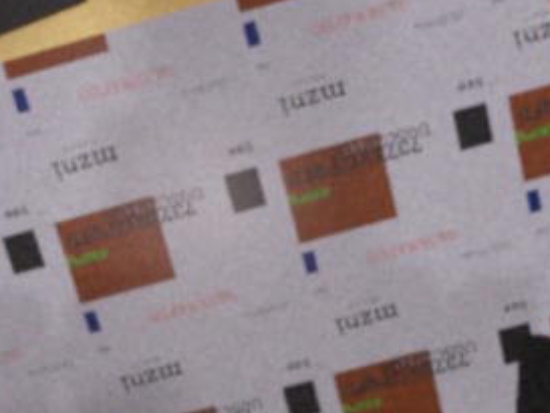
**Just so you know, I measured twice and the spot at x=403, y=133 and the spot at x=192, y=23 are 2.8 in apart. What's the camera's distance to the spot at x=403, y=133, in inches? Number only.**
7.7

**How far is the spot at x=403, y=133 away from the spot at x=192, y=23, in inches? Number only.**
2.8

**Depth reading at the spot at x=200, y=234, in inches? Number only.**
7.5

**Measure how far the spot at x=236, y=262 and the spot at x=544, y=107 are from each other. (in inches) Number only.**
4.1

